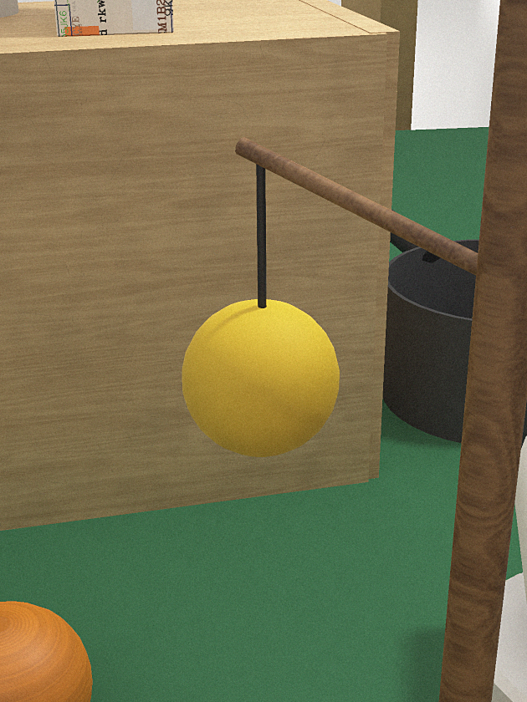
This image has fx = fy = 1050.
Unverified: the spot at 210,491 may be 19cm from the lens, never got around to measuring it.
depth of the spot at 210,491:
67cm.
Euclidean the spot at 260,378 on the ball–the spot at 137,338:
27cm.
